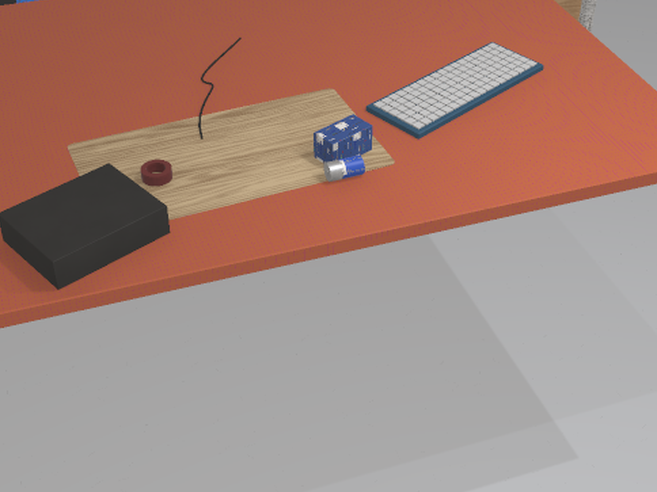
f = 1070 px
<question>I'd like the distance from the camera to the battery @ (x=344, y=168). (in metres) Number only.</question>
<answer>1.76</answer>
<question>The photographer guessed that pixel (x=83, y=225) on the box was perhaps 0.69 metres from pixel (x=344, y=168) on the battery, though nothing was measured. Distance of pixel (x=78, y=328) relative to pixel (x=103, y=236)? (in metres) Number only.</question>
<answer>1.35</answer>
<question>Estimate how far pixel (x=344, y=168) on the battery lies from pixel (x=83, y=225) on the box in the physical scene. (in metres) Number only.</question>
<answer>0.43</answer>
